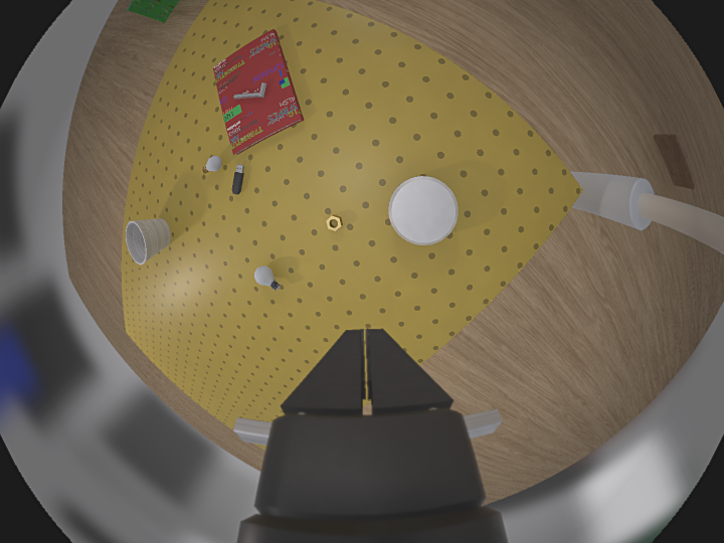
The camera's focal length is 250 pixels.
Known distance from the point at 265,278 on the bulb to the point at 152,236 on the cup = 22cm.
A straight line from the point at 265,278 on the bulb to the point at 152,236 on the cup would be 22cm long.
